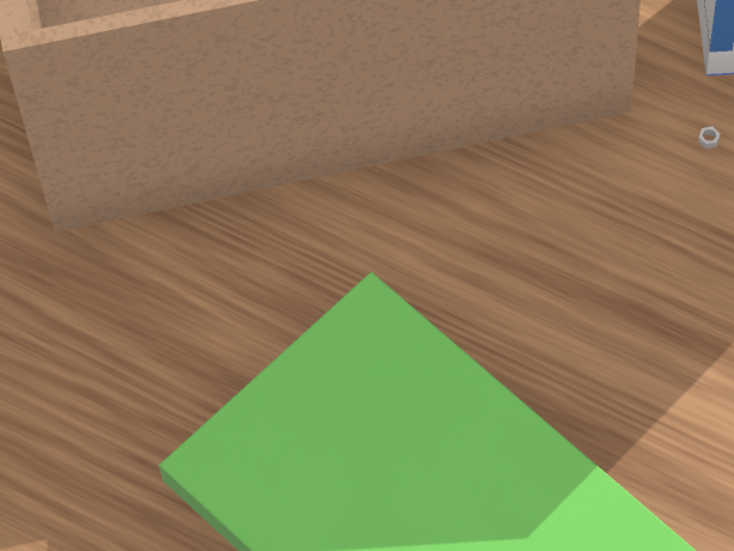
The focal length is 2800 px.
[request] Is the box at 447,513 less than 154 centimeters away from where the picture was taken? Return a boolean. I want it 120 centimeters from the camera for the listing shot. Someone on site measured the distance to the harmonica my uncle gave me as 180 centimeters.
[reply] true
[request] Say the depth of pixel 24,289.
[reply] Close to 140 centimeters.
